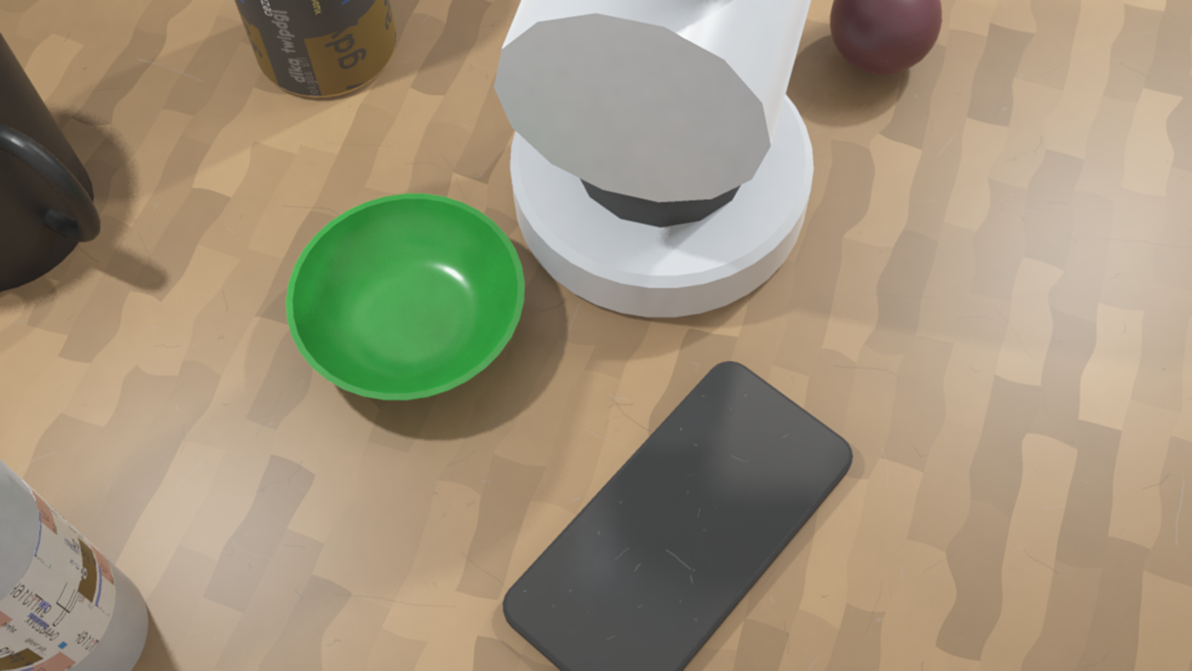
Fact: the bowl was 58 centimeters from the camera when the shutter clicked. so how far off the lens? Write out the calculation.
Distance from the camera ≈ 58.0 cm, as given
There's nothing to calculate: the depth is 58.0 cm.
